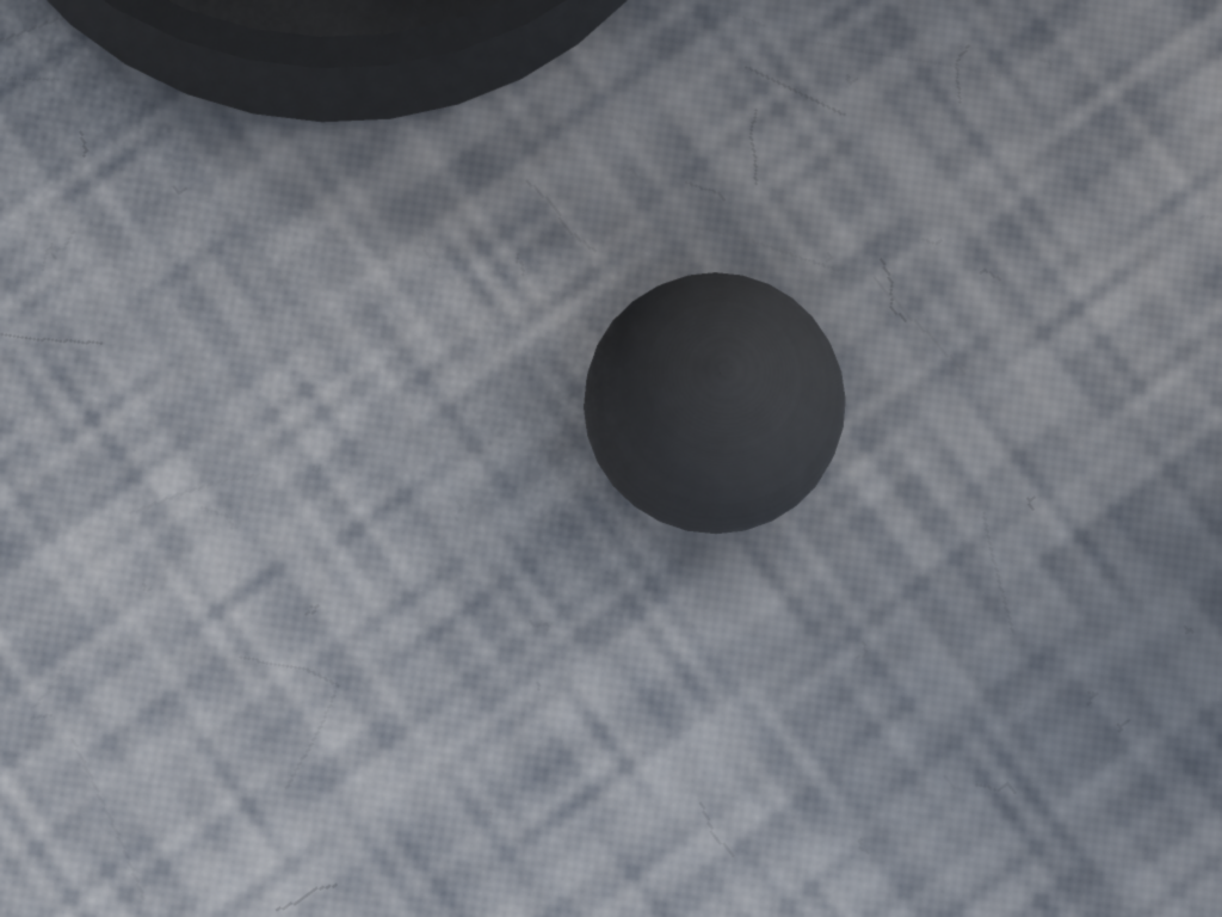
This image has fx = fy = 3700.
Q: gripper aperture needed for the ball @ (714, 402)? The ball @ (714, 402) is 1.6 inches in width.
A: The physical width of the ball @ (714, 402) comes out to 1.6 inches.
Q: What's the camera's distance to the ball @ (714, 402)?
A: The camera sees the ball @ (714, 402) at a depth of 22.4 inches.
